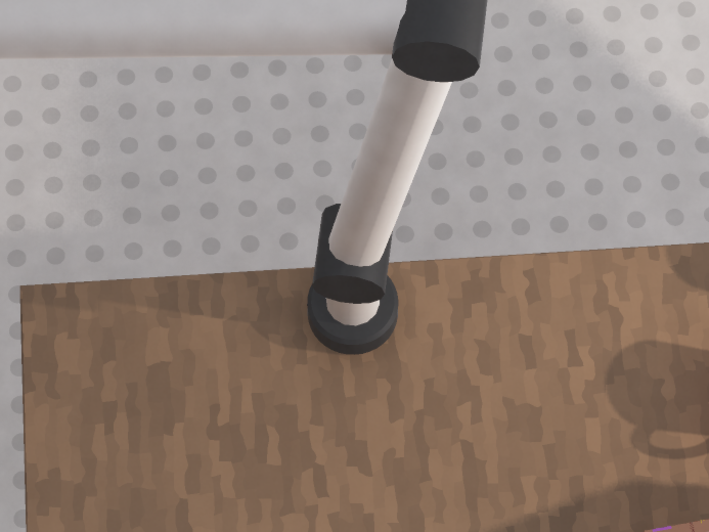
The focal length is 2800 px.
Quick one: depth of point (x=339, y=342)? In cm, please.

The camera is 276cm from point (x=339, y=342).

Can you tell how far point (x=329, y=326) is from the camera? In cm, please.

The depth is 276cm.

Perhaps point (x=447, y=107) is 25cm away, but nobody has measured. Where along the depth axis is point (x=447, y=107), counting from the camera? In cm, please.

Somewhere near 376cm.

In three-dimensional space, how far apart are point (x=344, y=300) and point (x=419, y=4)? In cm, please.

It's about 55cm.

